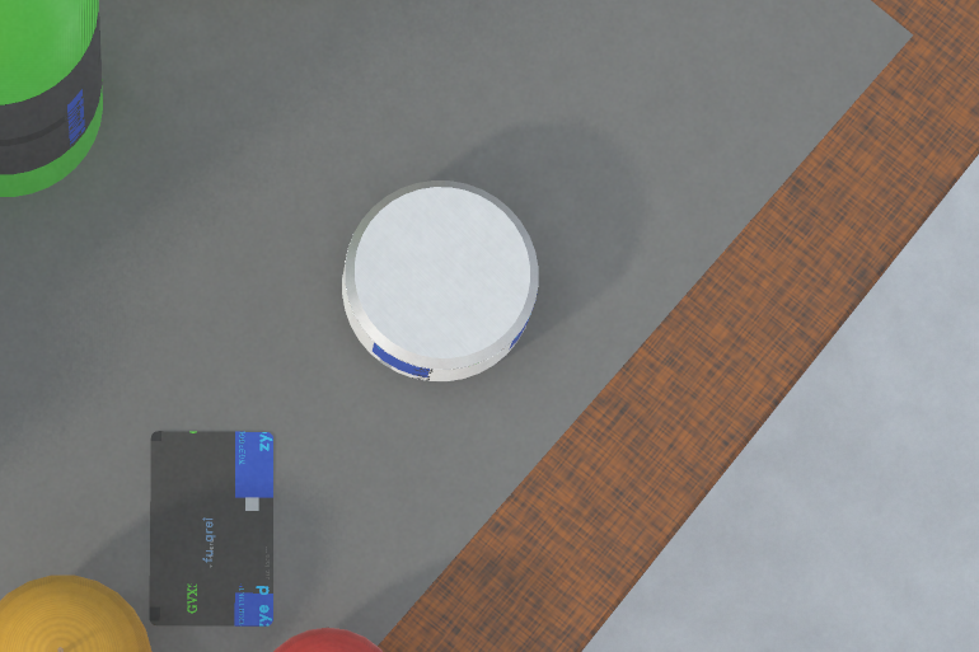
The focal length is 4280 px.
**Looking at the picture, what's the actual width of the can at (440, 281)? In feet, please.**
0.3 ft

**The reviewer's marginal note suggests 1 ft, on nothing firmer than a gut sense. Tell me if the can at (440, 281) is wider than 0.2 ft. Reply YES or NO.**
YES

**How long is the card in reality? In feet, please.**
0.3 ft

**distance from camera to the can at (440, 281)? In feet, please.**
6.1 ft

